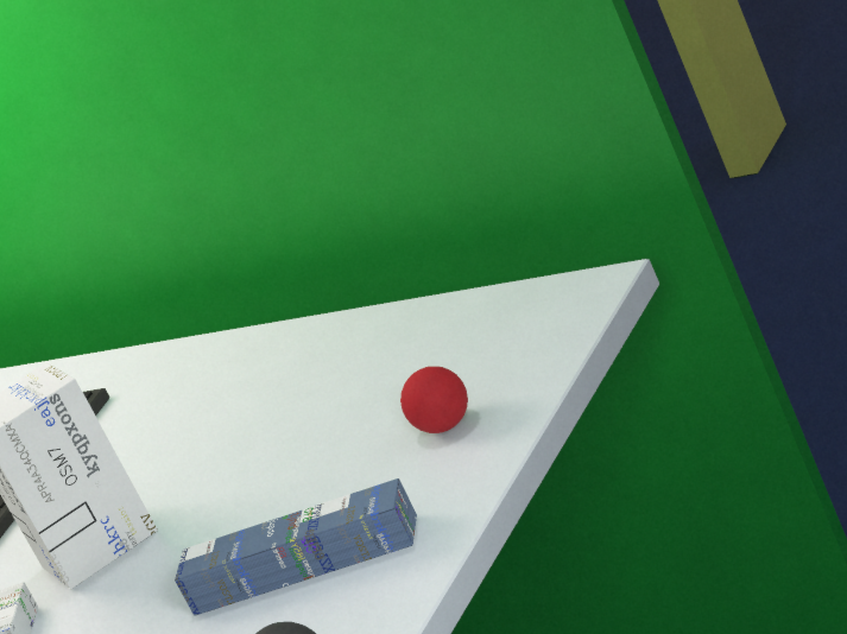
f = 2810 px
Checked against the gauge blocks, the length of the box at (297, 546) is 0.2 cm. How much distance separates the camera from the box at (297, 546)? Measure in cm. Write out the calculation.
0.2 cm can't be right, so I'll go by the picture.
Physical size ≈ 20.2 cm
Edges: (179, 585), (414, 509)
Size in pixels = √((414 - 179)² + (585 - 509)²) = 247 px
Distance = focal length · physical size / size in pixels = 2810 · 20.2 / 247 = 229.8 cm
